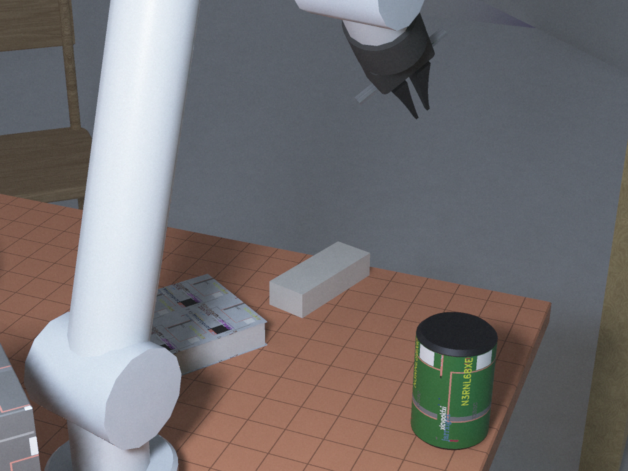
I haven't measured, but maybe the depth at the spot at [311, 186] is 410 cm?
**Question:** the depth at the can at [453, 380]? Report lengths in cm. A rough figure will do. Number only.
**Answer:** 96

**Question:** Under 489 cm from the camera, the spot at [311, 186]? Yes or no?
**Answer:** Yes.

